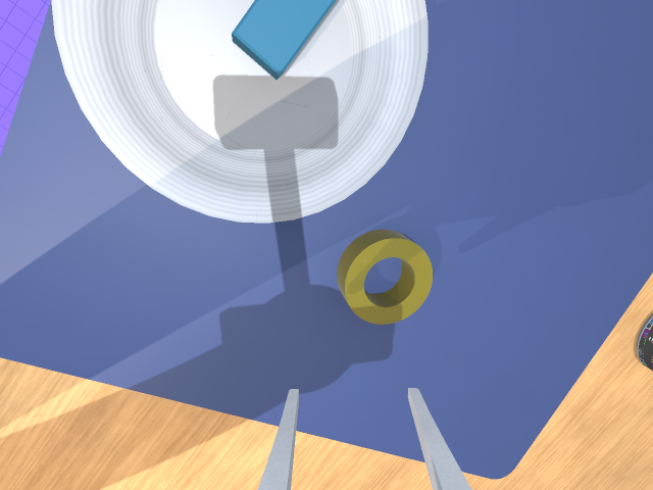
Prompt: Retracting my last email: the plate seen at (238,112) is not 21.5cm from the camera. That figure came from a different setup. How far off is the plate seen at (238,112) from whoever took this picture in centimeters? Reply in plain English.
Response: The plate seen at (238,112) is at a depth of 19.4cm.

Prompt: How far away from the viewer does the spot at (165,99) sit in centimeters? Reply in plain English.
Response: The spot at (165,99) is at a depth of 18.3cm.

